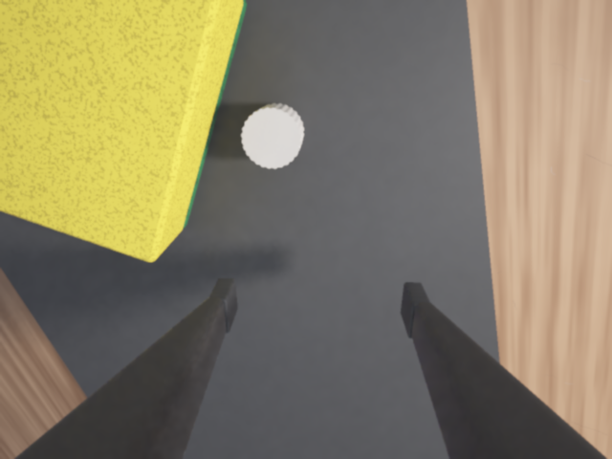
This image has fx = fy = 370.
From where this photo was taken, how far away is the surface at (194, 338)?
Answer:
107mm.
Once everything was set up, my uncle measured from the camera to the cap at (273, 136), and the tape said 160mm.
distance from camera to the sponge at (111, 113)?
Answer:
139mm.
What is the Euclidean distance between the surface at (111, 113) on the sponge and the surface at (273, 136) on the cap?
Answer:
63mm.
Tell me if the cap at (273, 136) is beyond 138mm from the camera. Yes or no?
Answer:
Yes.
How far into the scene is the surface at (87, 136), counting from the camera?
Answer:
143mm.
